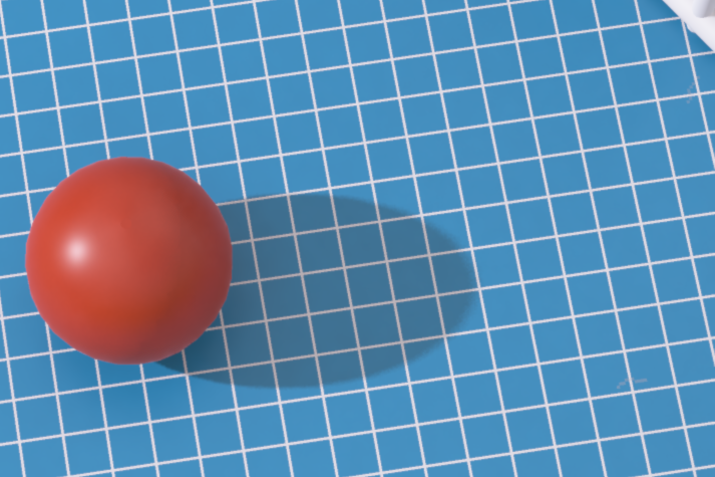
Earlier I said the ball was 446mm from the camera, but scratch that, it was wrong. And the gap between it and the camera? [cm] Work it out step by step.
Physical size ≈ 4.2 cm
Opposite edges: (25, 260), (231, 260)
Apparent size = 231 - 25 = 206 px
Focal length ≈ 2980 px
Distance from the camera = focal length · physical size / apparent size = 2980 · 4.2 / 206 = 60.8 cm
